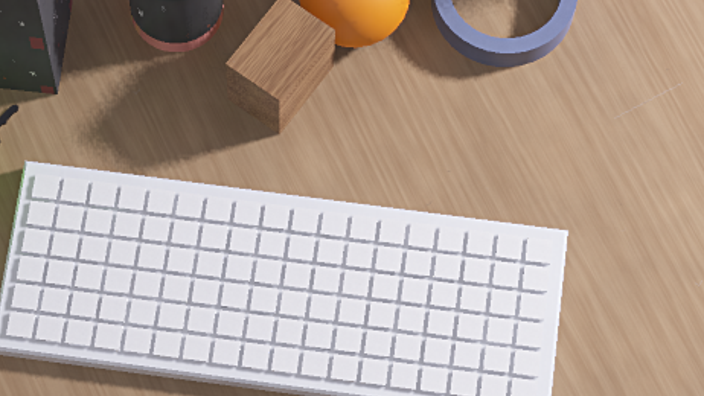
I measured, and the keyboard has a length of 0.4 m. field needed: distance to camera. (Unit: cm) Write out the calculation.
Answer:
Actual size ≈ 40.0 cm (as stated)
Edges: (8, 256), (556, 329)
Size in pixels = √((556 − 8)² + (329 − 256)²) = 553 px
Focal length ≈ 2580 px
Depth = focal length × actual size / size in pixels = 2580 × 40.0 / 553 = 186.6 cm
